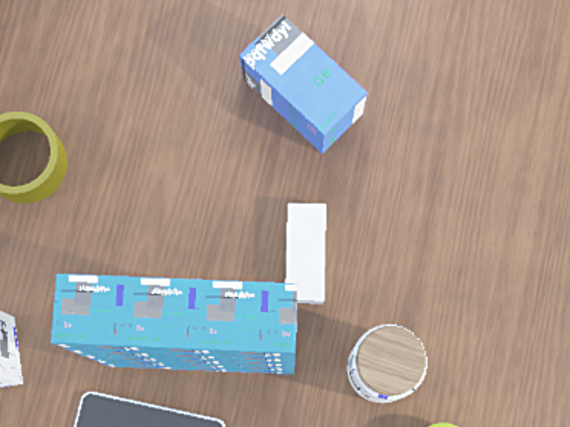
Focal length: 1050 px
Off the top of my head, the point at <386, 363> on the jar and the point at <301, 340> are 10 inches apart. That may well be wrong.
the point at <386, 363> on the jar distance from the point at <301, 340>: 5.9 inches.
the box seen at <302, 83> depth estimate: 44.2 inches.
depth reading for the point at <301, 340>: 44.8 inches.
